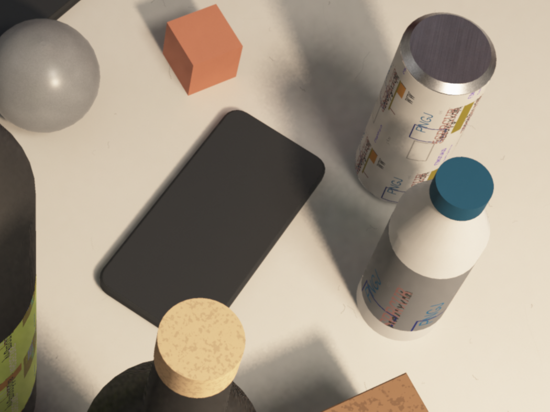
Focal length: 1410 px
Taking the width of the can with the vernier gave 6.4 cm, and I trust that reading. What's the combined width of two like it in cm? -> 12.8
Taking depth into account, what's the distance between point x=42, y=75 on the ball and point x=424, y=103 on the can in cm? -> 26.8
